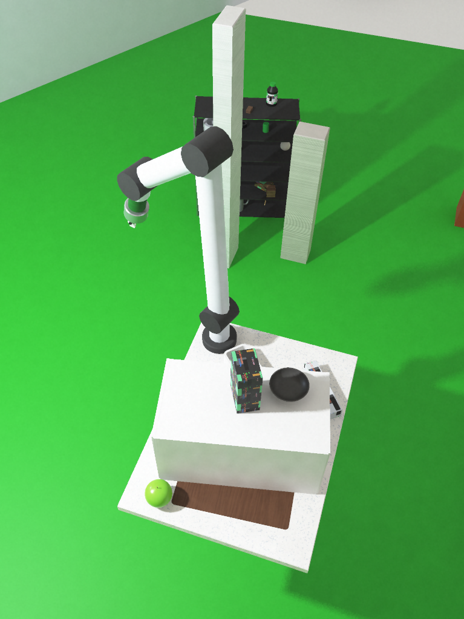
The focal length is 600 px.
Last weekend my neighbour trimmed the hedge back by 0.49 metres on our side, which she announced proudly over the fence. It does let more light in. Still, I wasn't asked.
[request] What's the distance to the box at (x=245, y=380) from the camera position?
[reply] 1.55 metres
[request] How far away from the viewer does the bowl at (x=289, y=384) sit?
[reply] 1.73 metres
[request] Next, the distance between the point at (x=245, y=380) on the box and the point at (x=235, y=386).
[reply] 0.08 metres
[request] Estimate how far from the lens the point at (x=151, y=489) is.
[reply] 1.73 metres
